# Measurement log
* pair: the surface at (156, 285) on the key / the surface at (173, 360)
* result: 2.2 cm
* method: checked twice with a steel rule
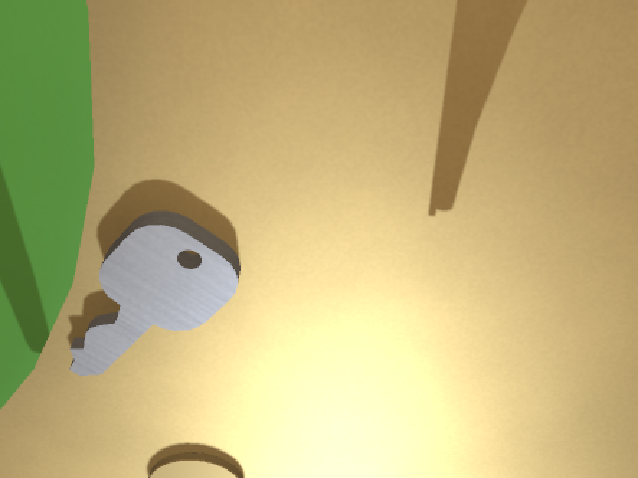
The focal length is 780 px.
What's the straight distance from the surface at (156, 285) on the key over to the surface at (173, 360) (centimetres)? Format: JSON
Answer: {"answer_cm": 2.2}
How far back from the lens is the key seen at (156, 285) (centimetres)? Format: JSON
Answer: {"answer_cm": 12.7}
